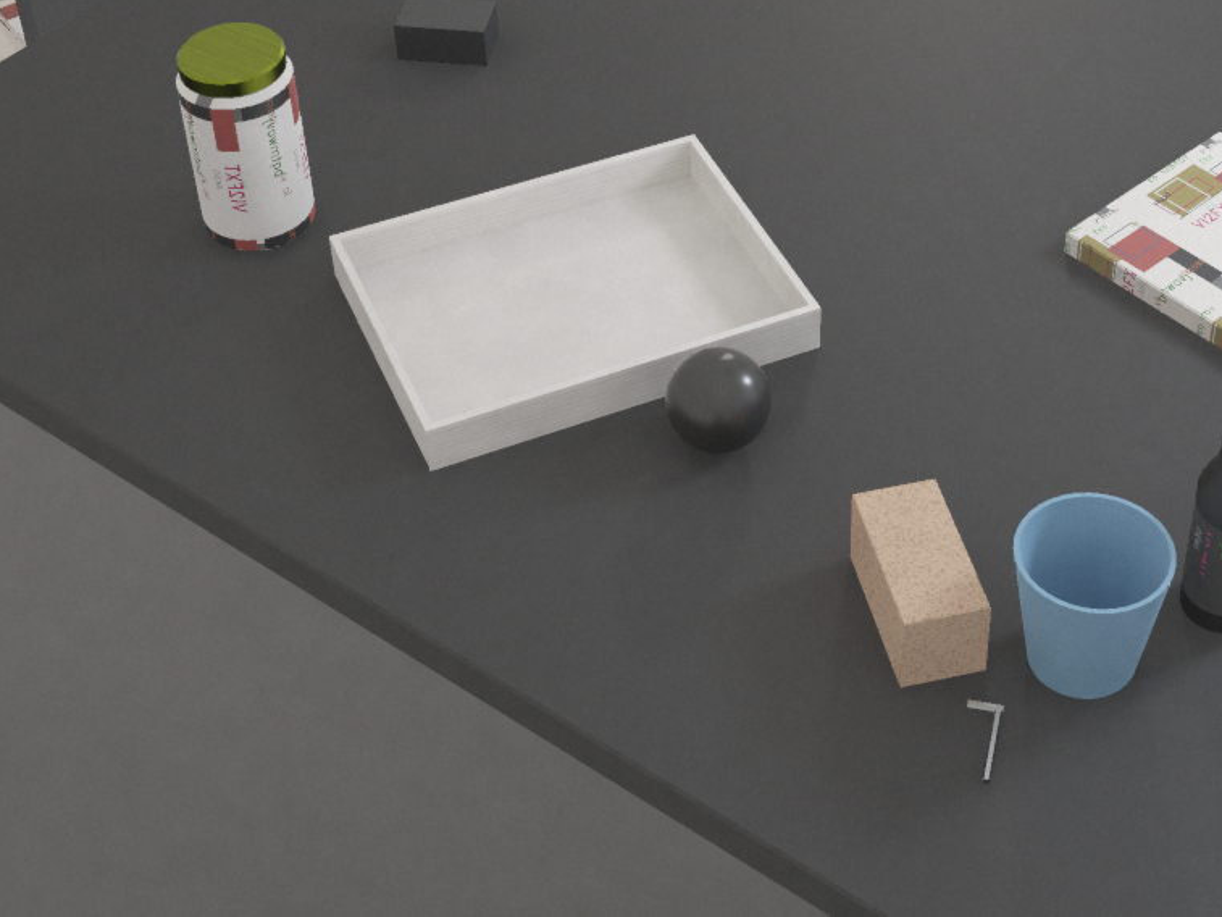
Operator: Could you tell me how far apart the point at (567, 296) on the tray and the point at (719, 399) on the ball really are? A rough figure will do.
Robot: It's about 0.2 metres.
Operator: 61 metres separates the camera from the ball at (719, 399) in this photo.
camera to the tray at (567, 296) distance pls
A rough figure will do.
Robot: It's 1.6 metres away.
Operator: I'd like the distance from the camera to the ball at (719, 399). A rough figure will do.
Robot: 61 metres can't be right. It looks like about 1.4 metres.
